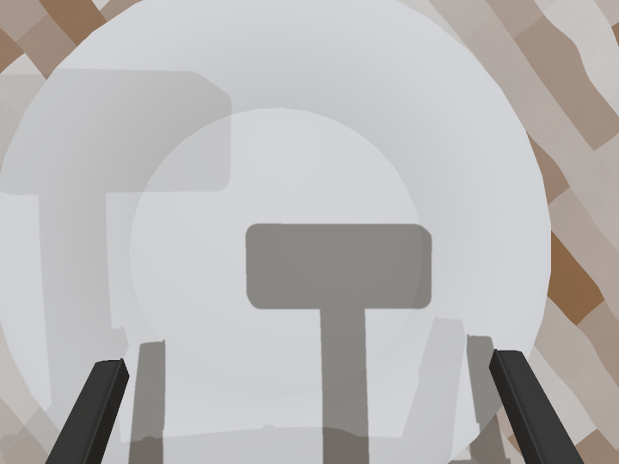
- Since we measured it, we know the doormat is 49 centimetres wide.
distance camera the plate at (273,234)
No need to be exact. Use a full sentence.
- The depth at the plate at (273,234) is 16 centimetres.
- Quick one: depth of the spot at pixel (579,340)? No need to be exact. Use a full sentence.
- The range from the camera to the spot at pixel (579,340) is 17 centimetres.
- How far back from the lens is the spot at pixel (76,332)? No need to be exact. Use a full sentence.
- Along the camera's viewing axis, the spot at pixel (76,332) is 15 centimetres out.
